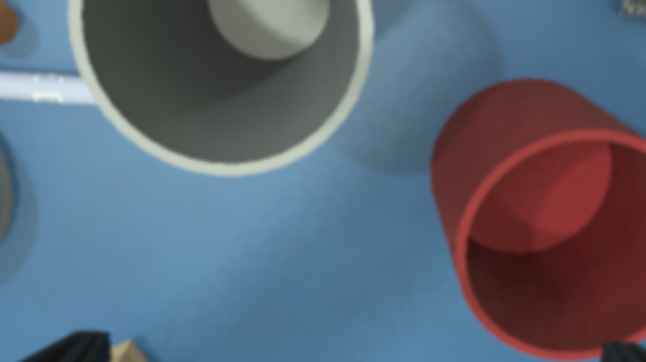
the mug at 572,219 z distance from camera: 0.298 metres
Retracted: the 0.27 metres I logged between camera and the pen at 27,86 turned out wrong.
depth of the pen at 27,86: 0.284 metres
